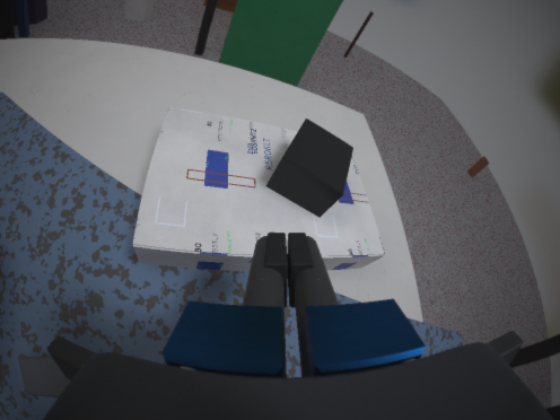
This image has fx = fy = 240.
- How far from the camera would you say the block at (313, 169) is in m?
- Depth: 0.156 m.
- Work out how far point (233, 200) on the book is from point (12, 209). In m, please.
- Just about 0.192 m.
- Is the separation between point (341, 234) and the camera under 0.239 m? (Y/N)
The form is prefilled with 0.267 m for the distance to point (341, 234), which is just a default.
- Y
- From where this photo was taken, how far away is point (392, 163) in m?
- Point (392, 163) sits about 1.571 m away.
